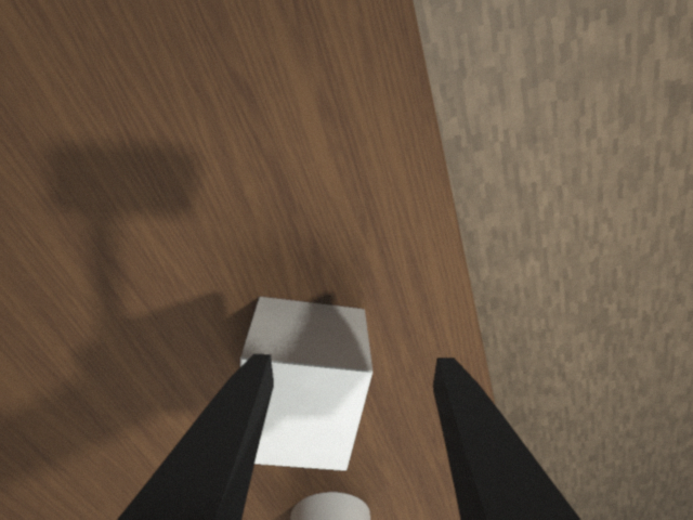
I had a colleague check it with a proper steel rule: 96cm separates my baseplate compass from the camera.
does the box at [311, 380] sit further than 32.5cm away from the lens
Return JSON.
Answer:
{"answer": false}
